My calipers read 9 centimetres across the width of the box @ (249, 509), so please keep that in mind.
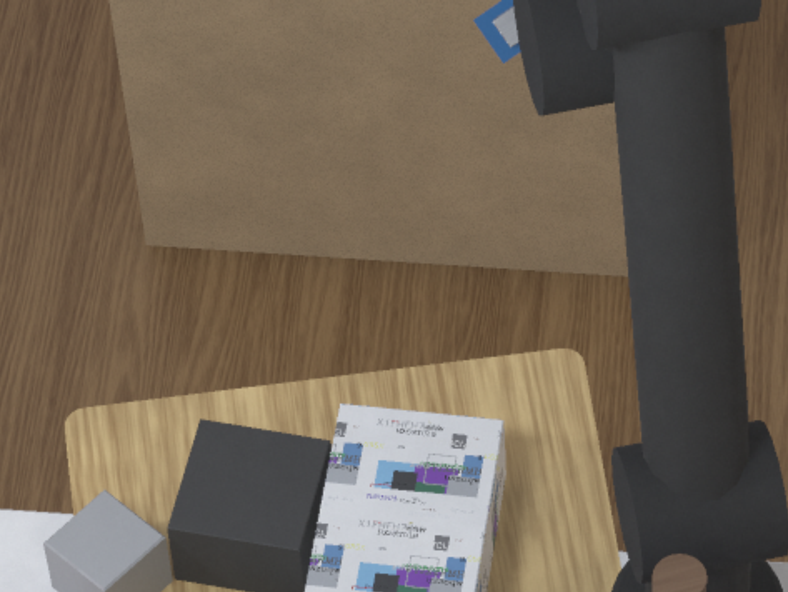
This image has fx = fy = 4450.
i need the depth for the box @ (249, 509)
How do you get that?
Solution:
True size = 9.0 cm (given)
Endpoints: (178, 496), (317, 521)
Size in pixels = sqrt((317 - 178)^2 + (521 - 496)^2) = 141 px
Depth = focal length * true size / size in pixels = 4450 * 9.0 / 141 = 284.0 cm
